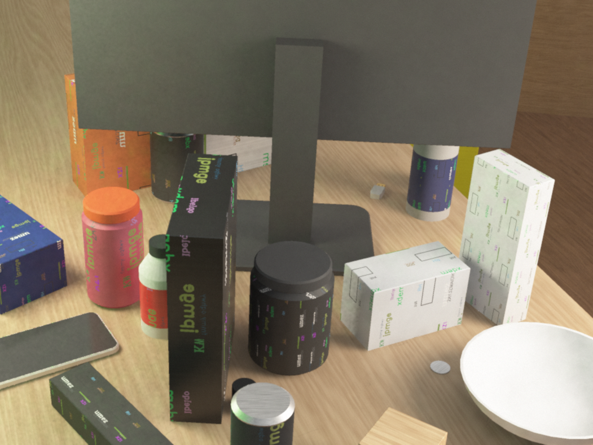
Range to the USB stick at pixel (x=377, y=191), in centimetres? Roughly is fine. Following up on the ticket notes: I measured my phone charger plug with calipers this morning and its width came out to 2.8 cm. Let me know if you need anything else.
138
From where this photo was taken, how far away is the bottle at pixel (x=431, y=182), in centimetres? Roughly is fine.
130
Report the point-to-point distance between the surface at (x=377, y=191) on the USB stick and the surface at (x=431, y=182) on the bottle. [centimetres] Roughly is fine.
10
